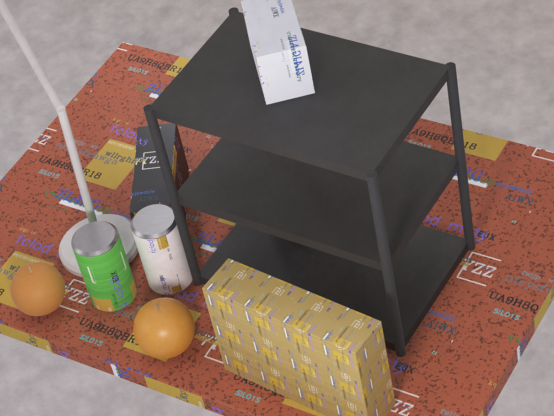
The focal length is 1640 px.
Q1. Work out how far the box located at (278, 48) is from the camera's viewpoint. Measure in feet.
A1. 6.6 feet

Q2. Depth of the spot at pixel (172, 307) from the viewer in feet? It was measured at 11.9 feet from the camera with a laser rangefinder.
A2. 11.9 feet

